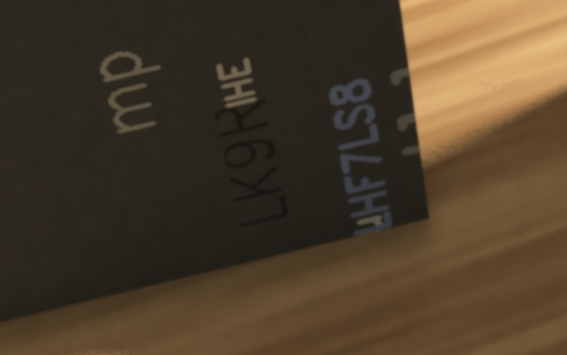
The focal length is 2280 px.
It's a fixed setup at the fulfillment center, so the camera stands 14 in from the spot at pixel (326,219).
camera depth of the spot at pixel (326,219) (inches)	14
